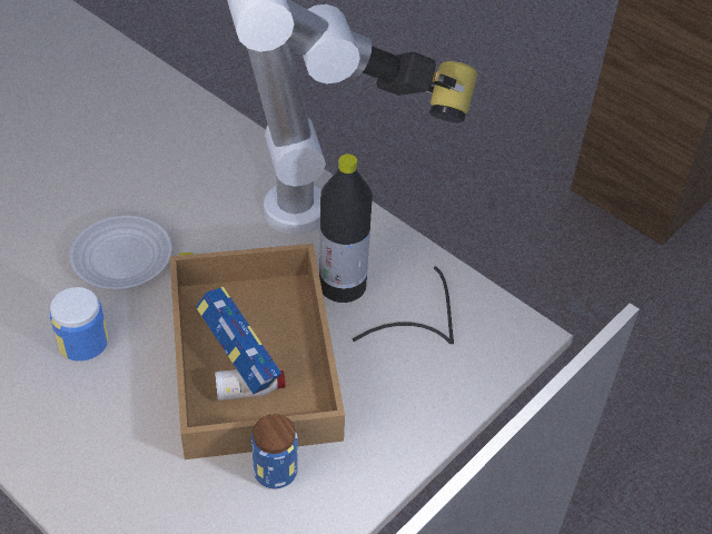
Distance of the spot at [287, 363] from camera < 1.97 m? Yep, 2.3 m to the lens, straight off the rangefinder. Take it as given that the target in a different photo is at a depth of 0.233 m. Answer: No
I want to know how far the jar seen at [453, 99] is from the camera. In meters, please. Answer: 2.4
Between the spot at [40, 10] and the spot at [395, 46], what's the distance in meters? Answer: 2.05
